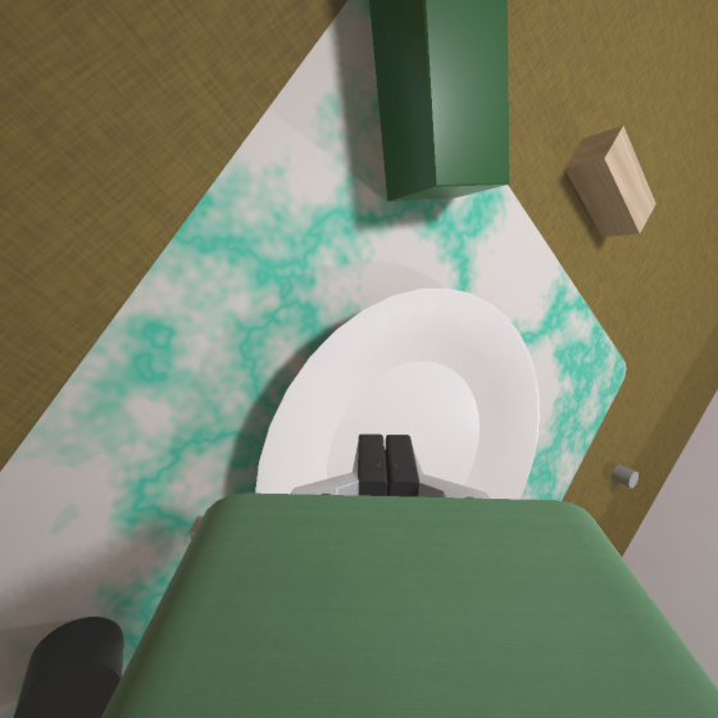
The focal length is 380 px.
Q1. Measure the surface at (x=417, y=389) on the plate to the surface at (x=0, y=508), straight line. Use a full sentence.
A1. The straight-line distance between the surface at (x=417, y=389) on the plate and the surface at (x=0, y=508) is 22.8 centimeters.

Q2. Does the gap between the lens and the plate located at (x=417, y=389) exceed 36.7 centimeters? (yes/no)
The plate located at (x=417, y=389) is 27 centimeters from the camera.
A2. no

